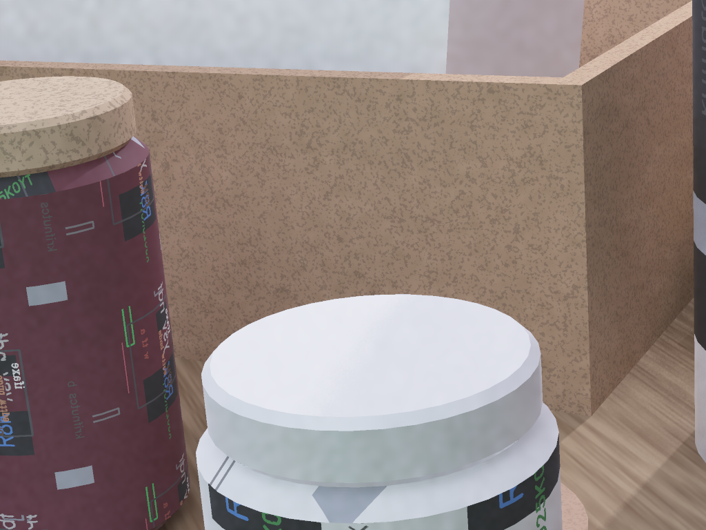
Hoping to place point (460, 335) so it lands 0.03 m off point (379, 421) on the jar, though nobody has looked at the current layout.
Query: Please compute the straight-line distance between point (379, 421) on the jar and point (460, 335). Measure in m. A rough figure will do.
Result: 0.04 m.
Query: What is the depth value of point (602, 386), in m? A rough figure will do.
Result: 0.55 m.
